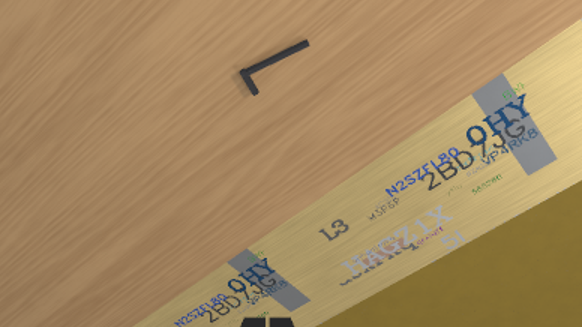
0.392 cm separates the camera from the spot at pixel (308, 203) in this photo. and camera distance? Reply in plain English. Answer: Roughly 0.392m. The 0.392 cm figure must have the wrong number or unit.
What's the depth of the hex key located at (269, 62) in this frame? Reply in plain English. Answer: Roughly 0.327m.
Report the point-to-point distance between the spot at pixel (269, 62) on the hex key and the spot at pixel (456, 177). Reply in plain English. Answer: It's about 0.155m.
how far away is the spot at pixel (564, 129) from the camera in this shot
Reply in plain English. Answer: It's roughly 0.371m from the lens.
